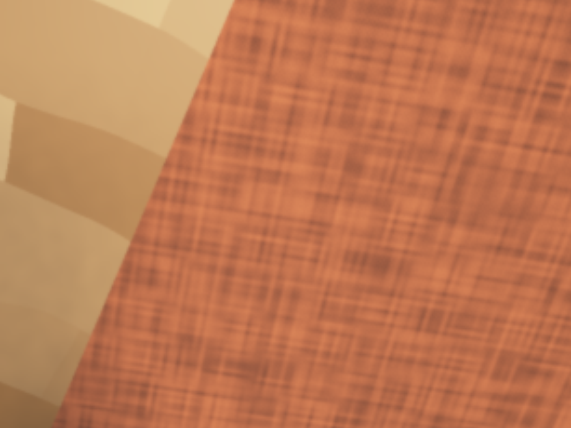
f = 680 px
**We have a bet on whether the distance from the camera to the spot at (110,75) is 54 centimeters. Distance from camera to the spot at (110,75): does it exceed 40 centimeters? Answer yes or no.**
No

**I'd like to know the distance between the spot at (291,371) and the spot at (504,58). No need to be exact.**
~15 centimeters

